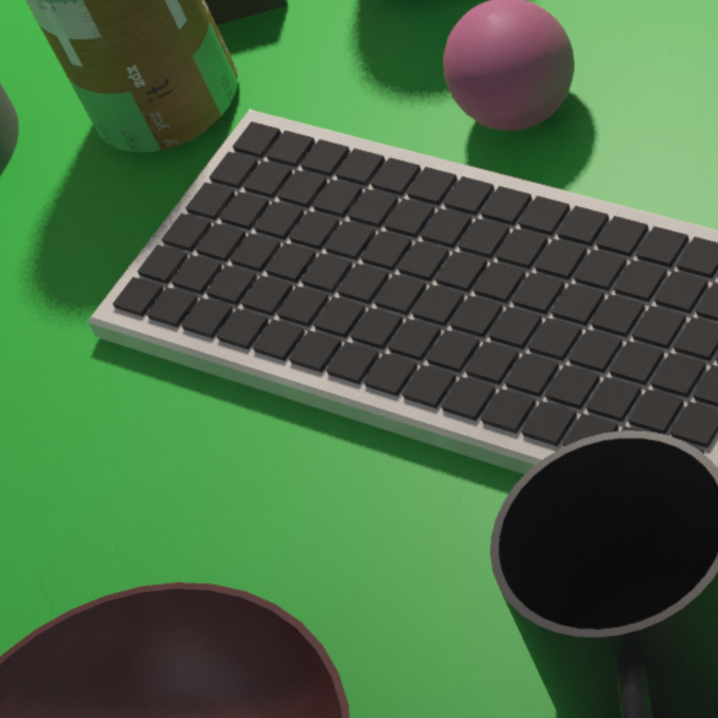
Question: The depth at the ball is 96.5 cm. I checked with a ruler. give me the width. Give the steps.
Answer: Depth = 96.5 cm (from the question)
Endpoints: (462, 18), (554, 110)
Span in the image = √((554 - 462)² + (110 - 18)²) = 130 px
Focal length ≈ 2610 px
Physical span = depth · span in the image / focal length = 96.5 · 130 / 2610 = 4.8 cm
